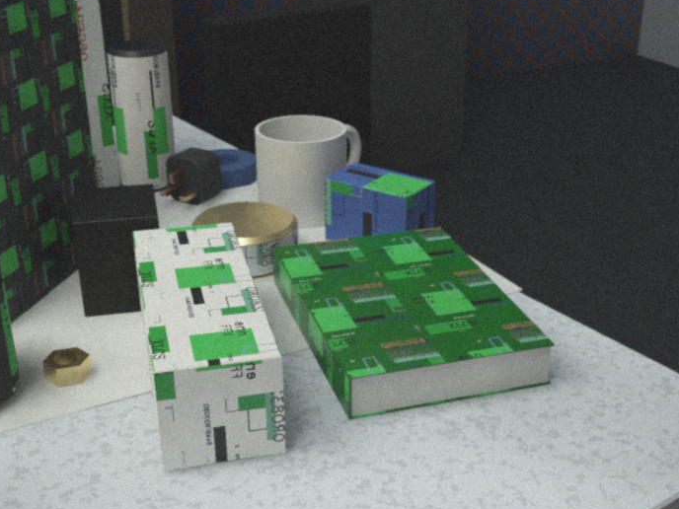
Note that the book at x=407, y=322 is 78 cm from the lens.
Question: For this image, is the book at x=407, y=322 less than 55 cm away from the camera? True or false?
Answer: false

